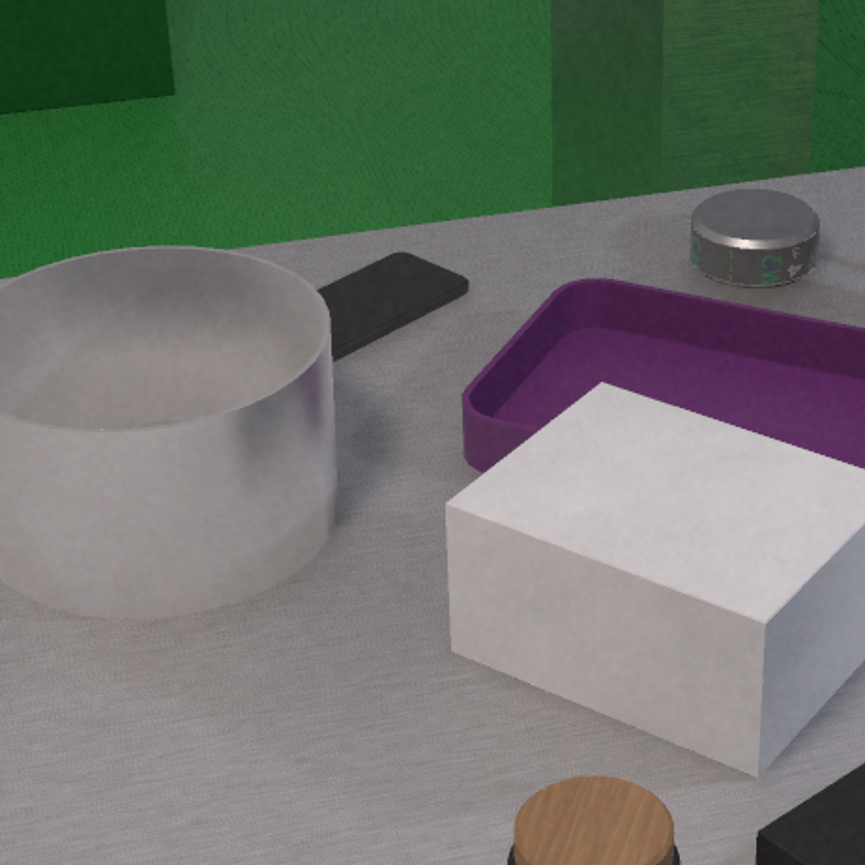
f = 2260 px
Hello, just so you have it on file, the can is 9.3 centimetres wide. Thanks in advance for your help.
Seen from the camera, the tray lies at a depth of 154.4 centimetres.
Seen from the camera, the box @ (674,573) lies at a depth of 118.8 centimetres.
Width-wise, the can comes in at 9.3 centimetres.
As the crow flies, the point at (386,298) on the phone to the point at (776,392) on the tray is 30.2 centimetres.
